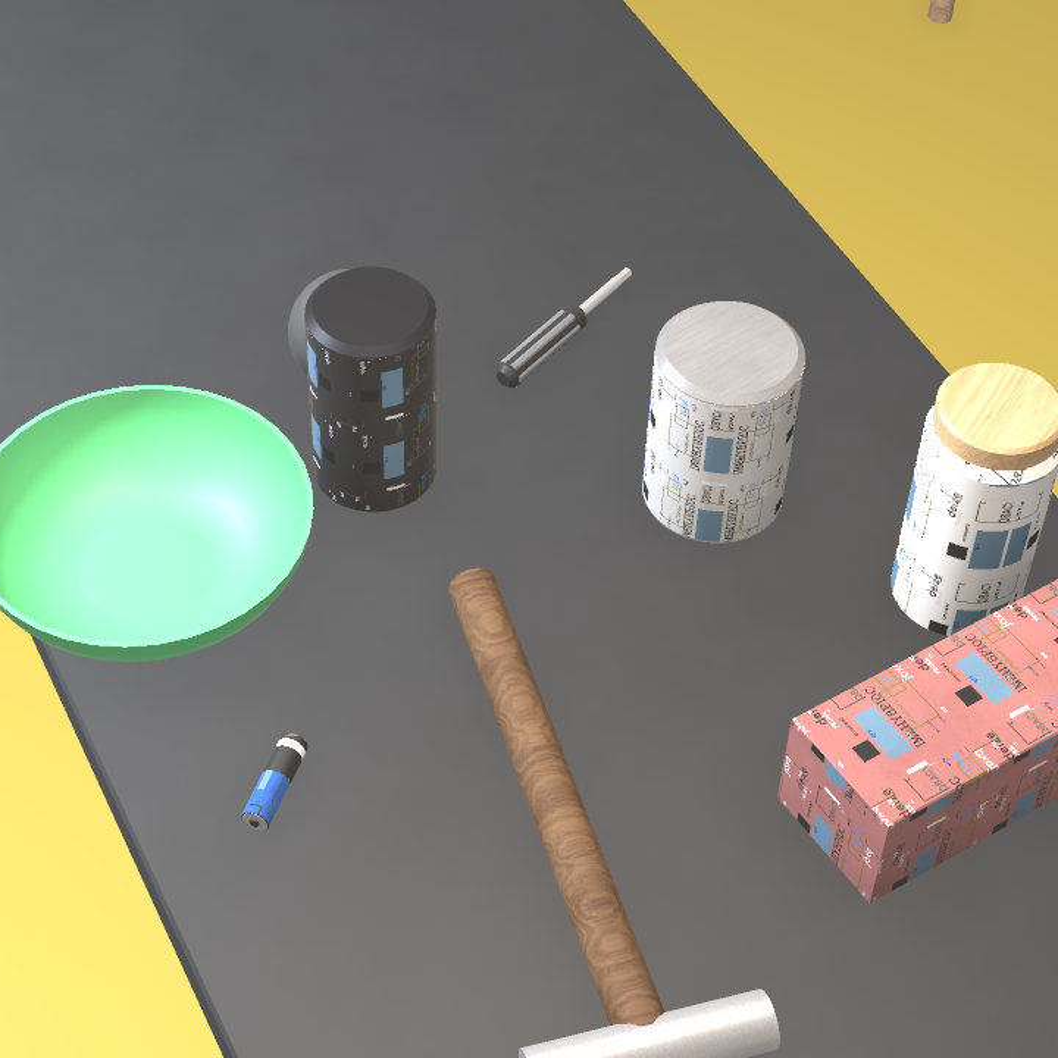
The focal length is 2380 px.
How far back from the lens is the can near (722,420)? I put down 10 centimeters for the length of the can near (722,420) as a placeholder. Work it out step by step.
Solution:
Physical span ≈ 12.6 cm
Edge pixels: (706, 542), (736, 301)
Span in the image = sqrt((736 - 706)^2 + (542 - 301)^2) = 243 px
Distance = focal length * physical span / span in the image = 2380 * 12.6 / 243 = 123.4 cm
